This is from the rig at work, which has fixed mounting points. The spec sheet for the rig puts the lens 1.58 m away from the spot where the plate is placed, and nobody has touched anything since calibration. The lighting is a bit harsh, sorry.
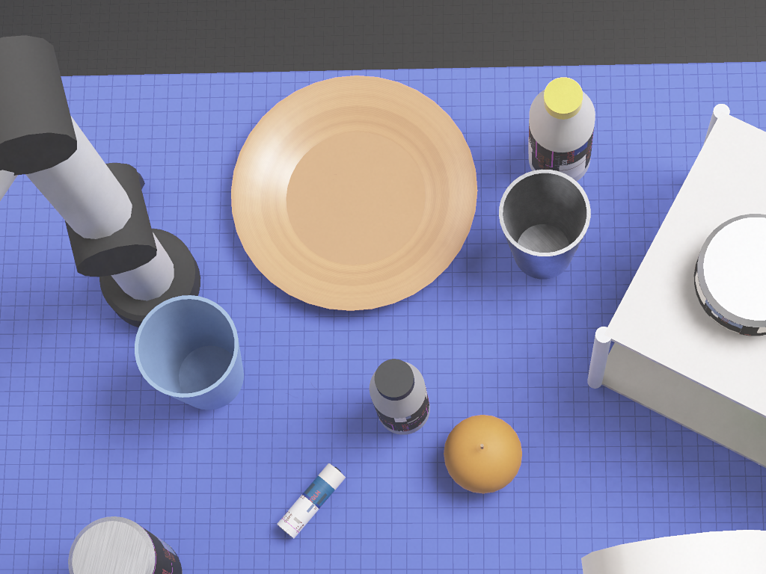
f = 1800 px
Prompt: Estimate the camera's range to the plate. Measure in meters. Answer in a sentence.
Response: It's 1.58 m, as stated.

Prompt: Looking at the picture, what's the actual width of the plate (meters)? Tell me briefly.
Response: 0.21 m

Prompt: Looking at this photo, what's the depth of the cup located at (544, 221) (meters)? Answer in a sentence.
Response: The camera is 1.55 m from the cup located at (544, 221).

